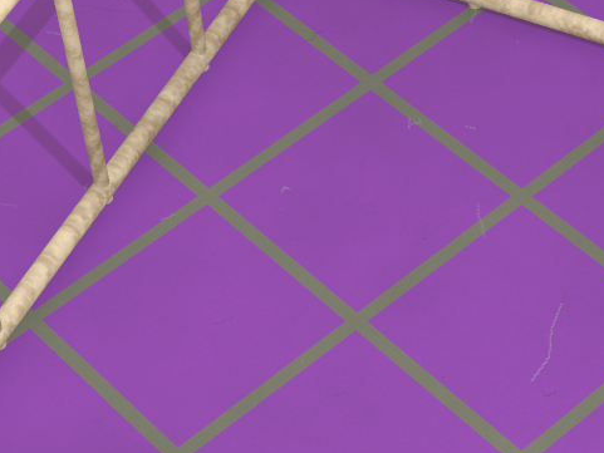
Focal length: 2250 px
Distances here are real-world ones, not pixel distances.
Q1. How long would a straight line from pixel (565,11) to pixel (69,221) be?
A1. ~0.131m

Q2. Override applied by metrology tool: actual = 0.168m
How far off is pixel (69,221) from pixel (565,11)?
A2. The stated value is 0.168m.

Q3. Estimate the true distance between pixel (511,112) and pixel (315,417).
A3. I get 0.125m.

